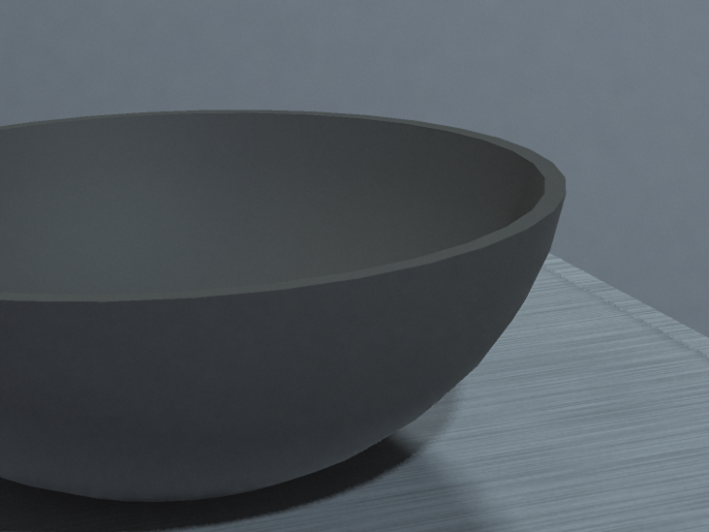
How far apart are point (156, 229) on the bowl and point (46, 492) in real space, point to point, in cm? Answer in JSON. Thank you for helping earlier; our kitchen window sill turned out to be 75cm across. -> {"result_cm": 7.3}
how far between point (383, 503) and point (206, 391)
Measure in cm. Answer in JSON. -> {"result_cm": 4.3}
